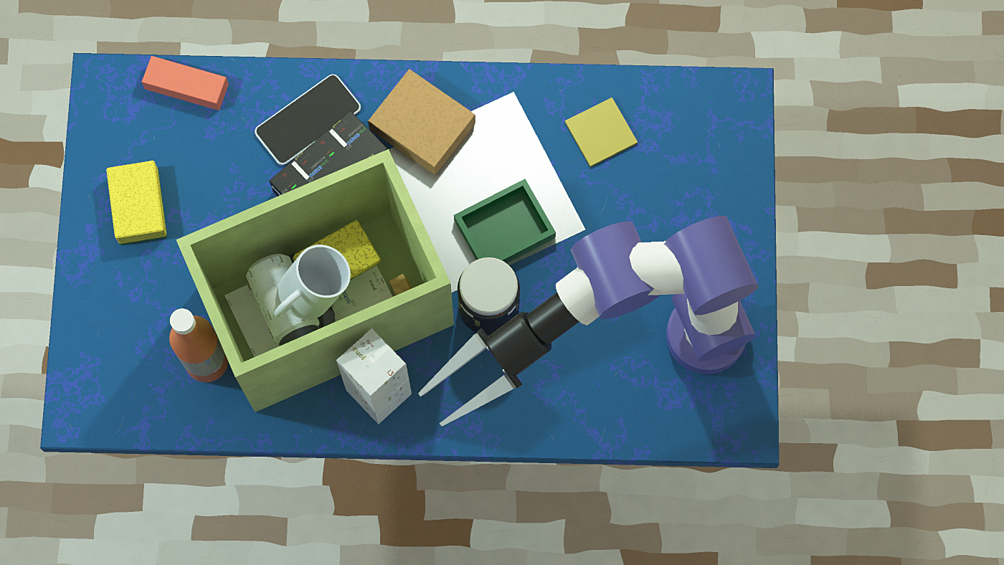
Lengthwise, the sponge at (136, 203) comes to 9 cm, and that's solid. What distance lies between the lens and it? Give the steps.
Actual span ~ 9.0 cm (as stated)
Opposite edges: (131, 164), (141, 241)
Span in pixels = sqrt((141 - 131)**2 + (241 - 164)**2) = 78 px
Focal length ~ 2030 px
Depth = focal length * actual span / span in pixels = 2030 * 9.0 / 78 = 234.2 cm
